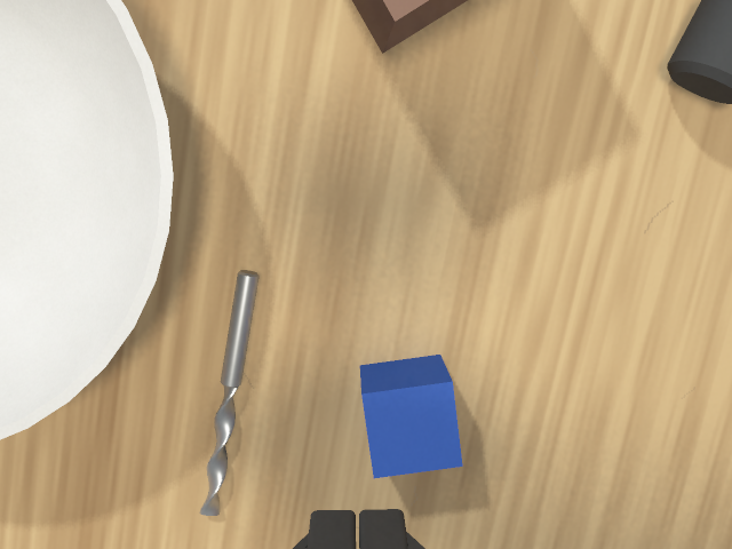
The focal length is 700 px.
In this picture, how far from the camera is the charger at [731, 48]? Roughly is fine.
18 centimeters
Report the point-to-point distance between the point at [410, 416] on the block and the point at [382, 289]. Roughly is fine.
4 centimeters
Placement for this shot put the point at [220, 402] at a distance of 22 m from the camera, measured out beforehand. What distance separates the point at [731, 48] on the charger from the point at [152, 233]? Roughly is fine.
16 centimeters
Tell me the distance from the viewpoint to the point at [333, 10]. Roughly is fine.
20 centimeters
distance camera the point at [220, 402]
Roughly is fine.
22 m can't be right. It looks like about 22 centimeters.
